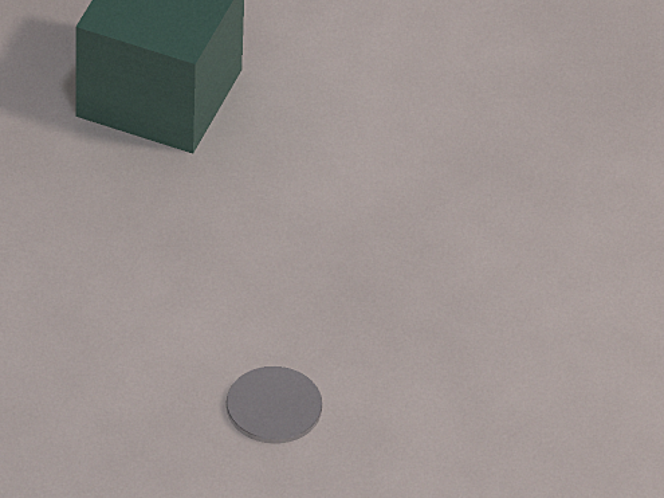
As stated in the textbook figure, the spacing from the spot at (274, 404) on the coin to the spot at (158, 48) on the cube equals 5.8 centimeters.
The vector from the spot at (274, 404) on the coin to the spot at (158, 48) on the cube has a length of 5.8 centimeters.
